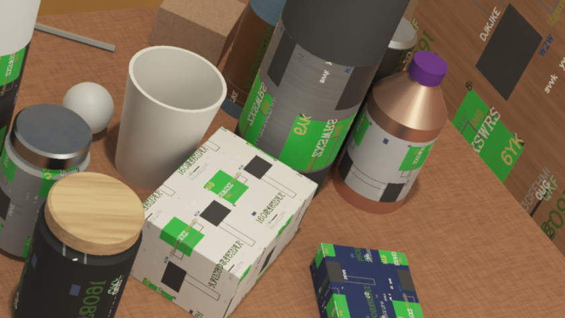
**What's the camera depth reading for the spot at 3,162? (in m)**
0.9

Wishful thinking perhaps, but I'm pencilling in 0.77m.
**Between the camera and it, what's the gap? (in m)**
0.9

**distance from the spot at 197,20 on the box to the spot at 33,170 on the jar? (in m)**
0.323

